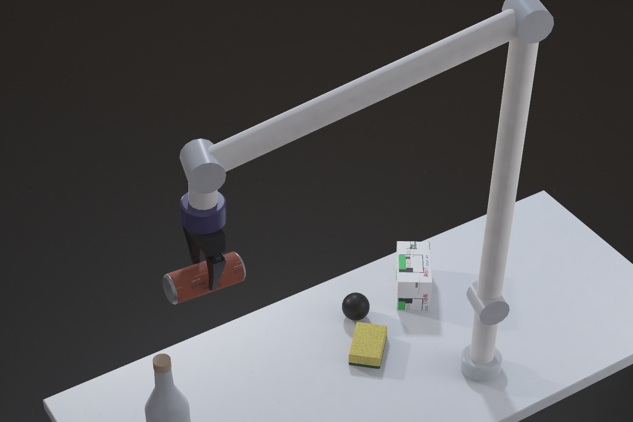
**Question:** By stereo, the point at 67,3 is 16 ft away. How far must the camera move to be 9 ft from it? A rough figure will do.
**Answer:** That comes to 7 ft.

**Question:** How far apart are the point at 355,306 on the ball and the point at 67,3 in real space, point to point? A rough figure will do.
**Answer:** It comes to 9 ft.

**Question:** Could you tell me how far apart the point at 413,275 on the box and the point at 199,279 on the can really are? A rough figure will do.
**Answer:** 2 ft

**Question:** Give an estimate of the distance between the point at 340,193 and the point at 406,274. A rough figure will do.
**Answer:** I get 5 ft.

